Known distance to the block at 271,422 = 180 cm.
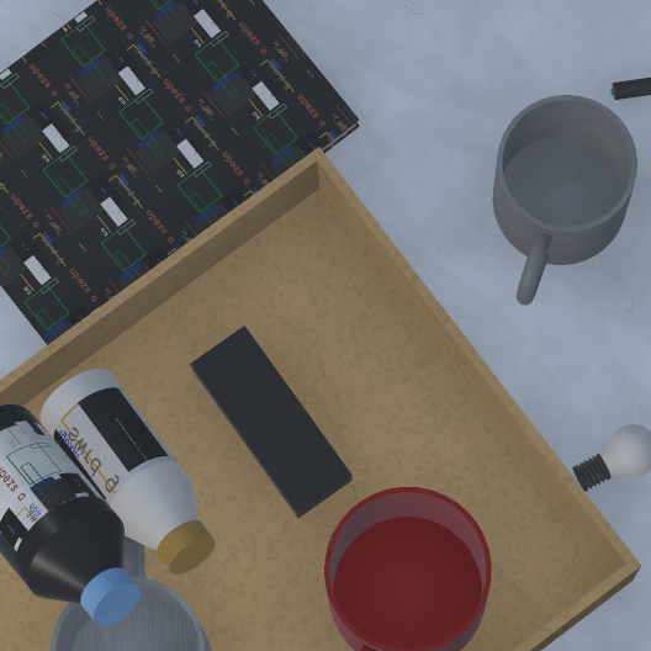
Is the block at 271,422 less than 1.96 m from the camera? Yes.
